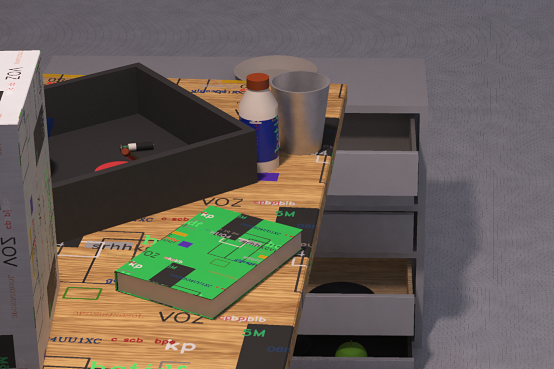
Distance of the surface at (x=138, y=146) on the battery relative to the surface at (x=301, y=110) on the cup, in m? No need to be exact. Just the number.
0.2
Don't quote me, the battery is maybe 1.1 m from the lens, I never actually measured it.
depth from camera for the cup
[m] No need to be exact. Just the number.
2.1
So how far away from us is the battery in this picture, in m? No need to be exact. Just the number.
2.2
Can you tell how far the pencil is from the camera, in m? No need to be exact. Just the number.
2
